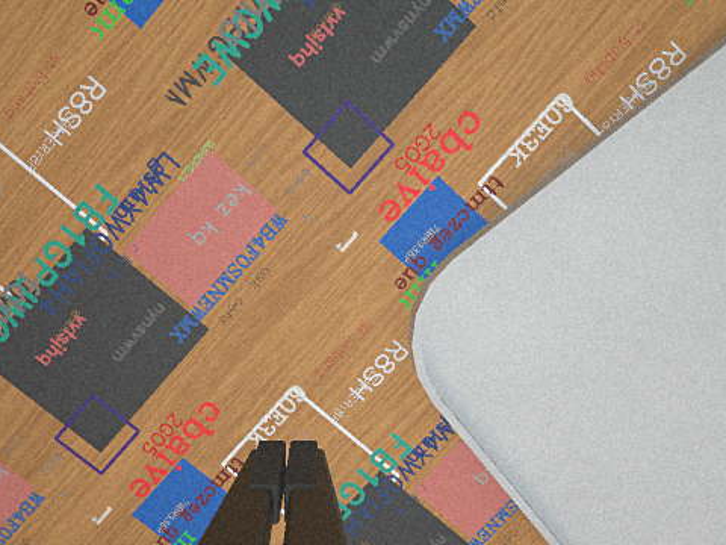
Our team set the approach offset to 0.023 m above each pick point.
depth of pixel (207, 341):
0.274 m.
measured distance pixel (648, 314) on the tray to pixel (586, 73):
0.107 m.
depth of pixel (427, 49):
0.26 m.
